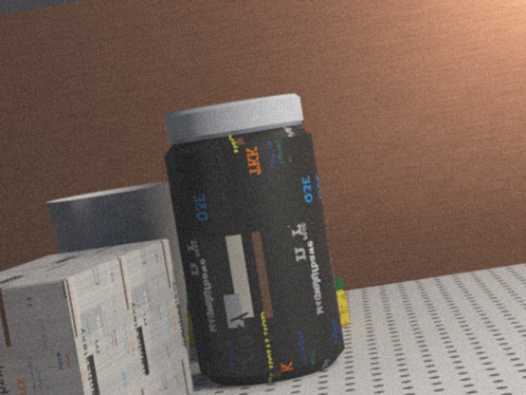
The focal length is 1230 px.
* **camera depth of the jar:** 570 millimetres
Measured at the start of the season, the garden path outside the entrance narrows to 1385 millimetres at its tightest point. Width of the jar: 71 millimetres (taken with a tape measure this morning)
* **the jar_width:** 71 millimetres
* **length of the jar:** 132 millimetres
